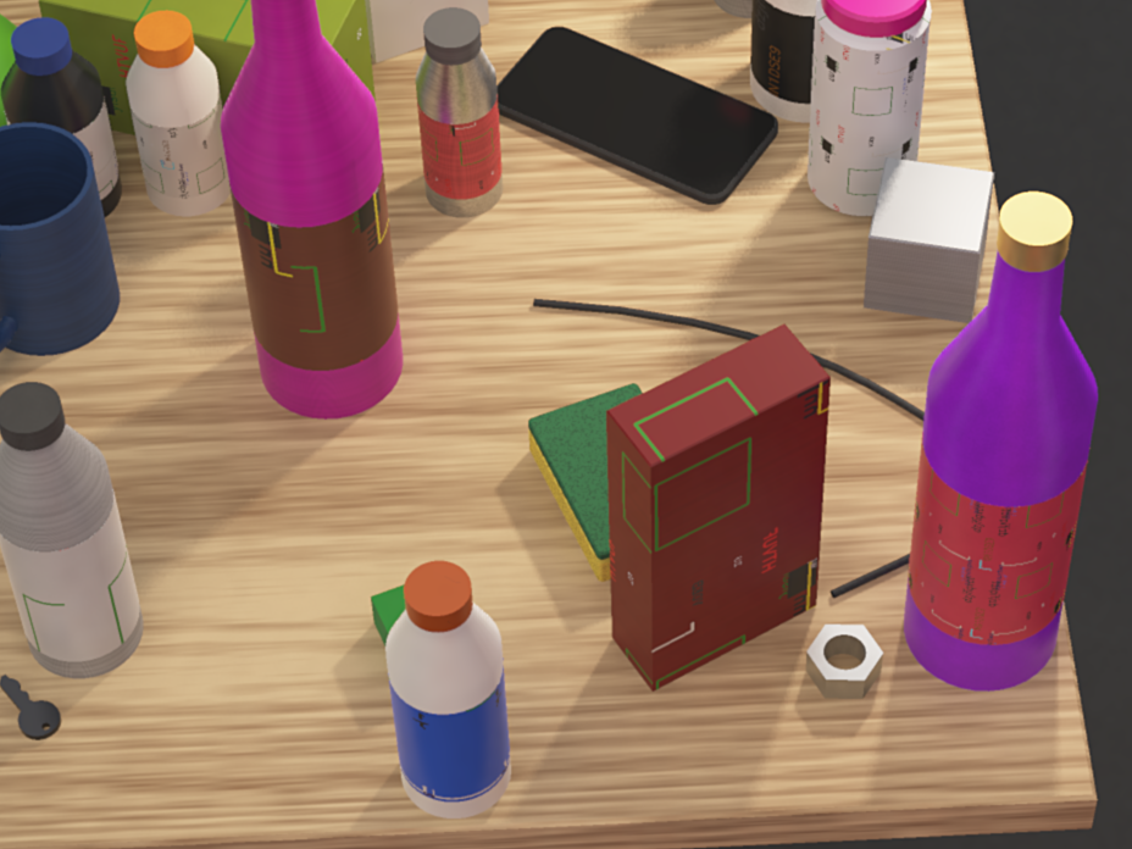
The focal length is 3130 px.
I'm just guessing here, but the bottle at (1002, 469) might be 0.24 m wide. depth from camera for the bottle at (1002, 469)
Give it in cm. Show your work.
True size ≈ 7.4 cm
Endpoints: (924, 427), (1087, 455)
Size in the image = √((1087 − 924)² + (455 − 427)²) = 165 px
Distance from the camera = focal length × true size / size in the image = 3130 × 7.4 / 165 = 140.4 cm
